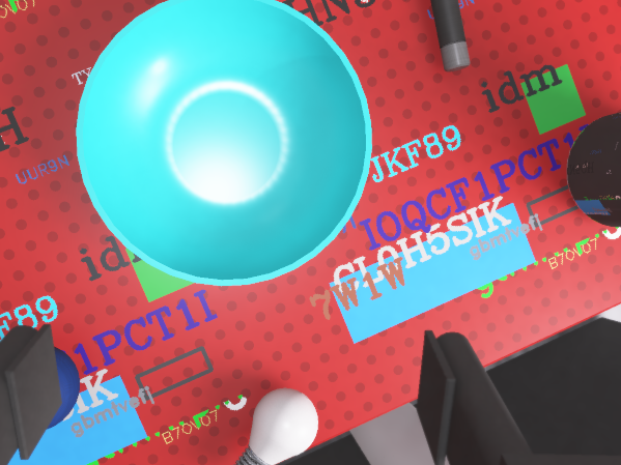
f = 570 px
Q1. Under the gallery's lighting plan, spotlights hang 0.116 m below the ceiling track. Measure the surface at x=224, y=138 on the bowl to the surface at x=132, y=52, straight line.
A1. roughly 0.063 m

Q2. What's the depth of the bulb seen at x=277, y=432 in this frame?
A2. roughly 0.285 m

